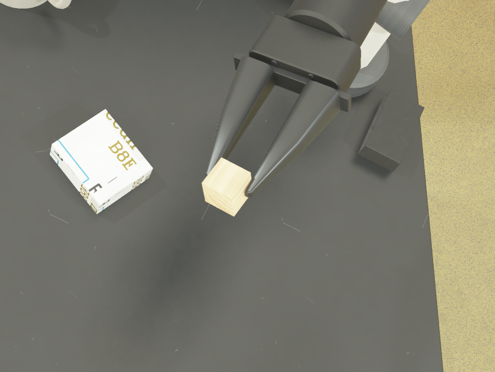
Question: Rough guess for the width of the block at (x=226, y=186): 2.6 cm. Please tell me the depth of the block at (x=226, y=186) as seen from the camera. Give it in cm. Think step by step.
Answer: Physical size ≈ 3.7 cm
Edges: (207, 176), (247, 197)
Size in pixels = √((247 − 207)² + (197 − 176)²) = 45 px
Focal length ≈ 1190 px
Distance from the camera = focal length × physical size / size in pixels = 1190 × 3.7 / 45 = 97.8 cm
